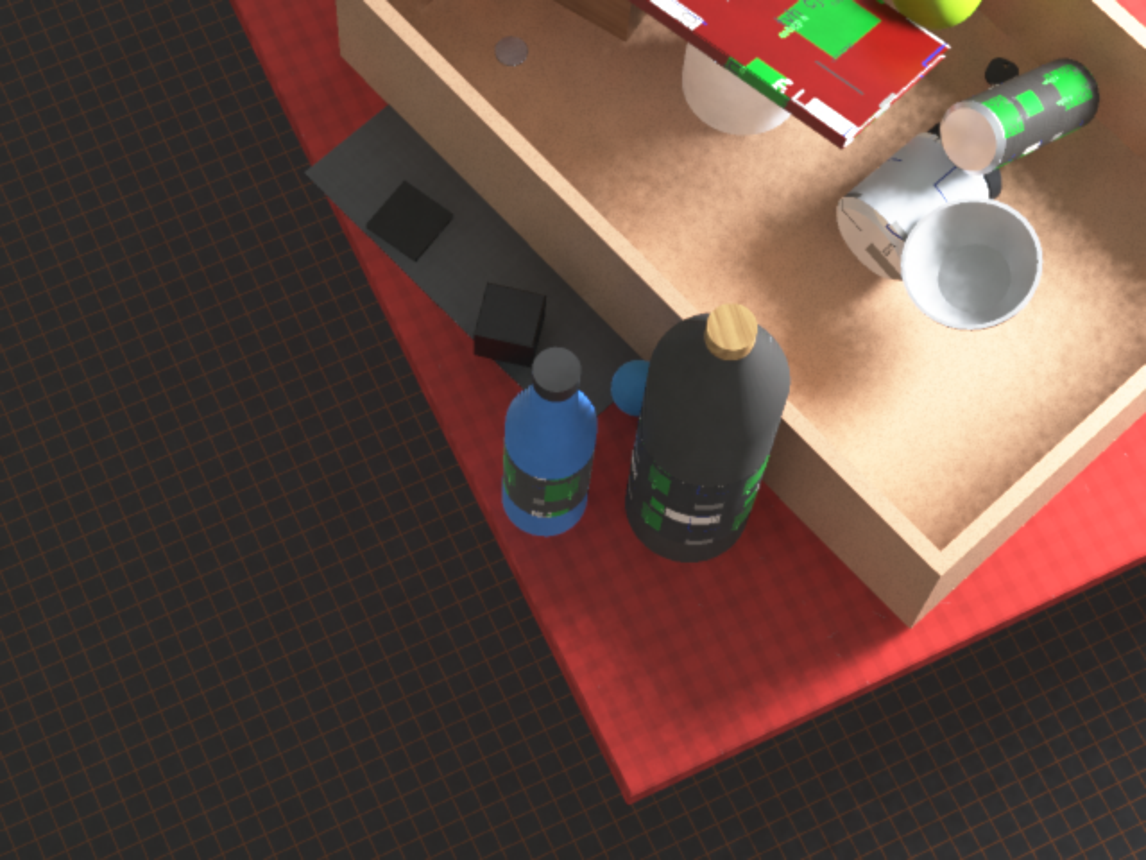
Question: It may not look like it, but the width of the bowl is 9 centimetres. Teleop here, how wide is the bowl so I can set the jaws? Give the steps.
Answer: Physical size ≈ 9.0 cm (given)
No estimate is needed, so the answer is 9.0 cm.
